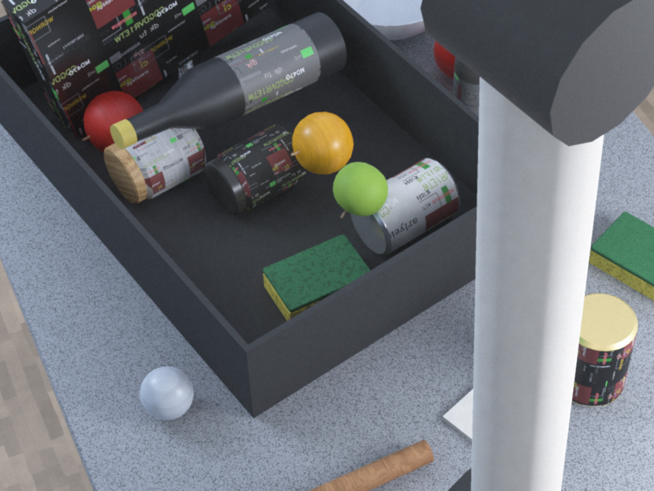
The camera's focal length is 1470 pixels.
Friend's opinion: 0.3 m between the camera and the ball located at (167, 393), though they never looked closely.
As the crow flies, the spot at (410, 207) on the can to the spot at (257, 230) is 0.19 m.
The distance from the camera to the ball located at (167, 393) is 1.53 m.
